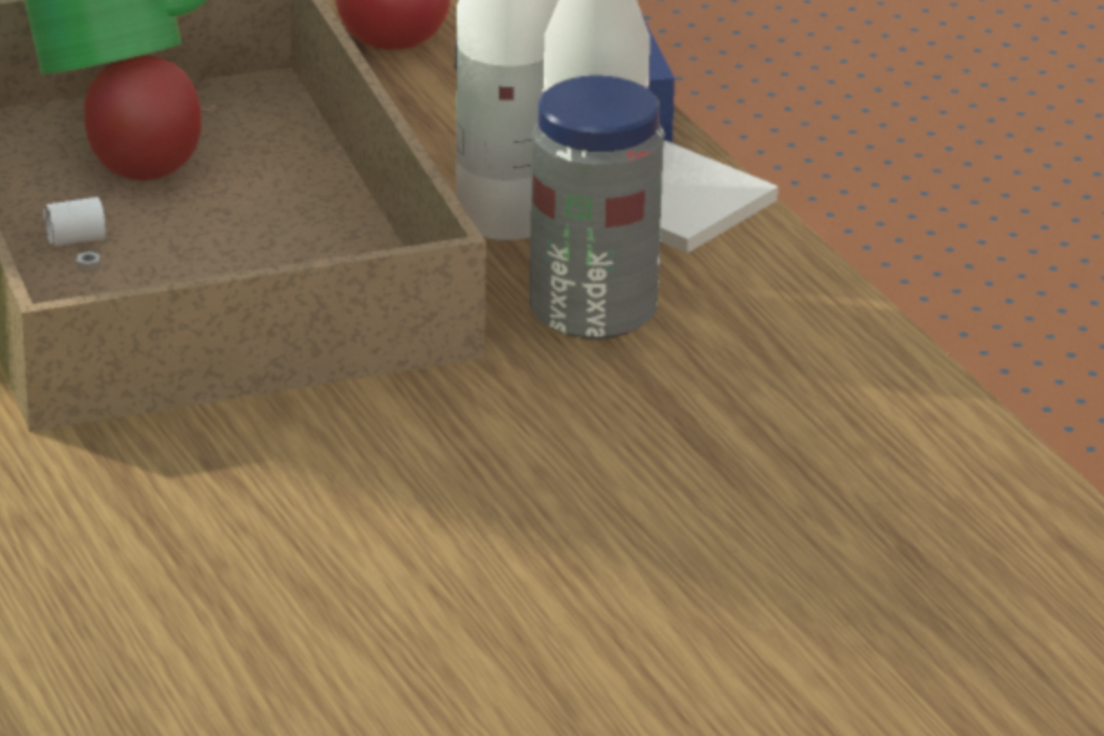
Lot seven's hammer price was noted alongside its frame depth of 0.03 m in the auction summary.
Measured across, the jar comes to 0.07 m.
